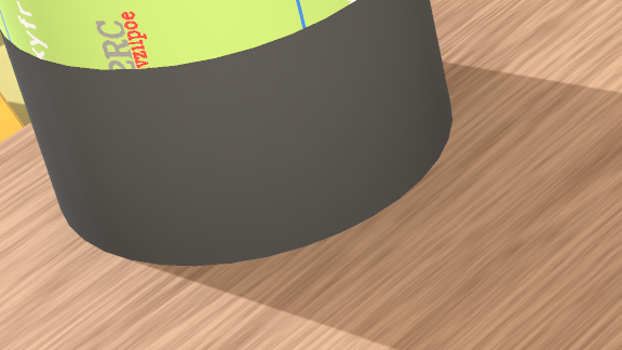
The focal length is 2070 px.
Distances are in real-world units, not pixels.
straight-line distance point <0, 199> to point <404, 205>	8 centimeters
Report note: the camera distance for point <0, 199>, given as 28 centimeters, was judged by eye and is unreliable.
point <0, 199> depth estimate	40 centimeters
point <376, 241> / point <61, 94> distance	6 centimeters
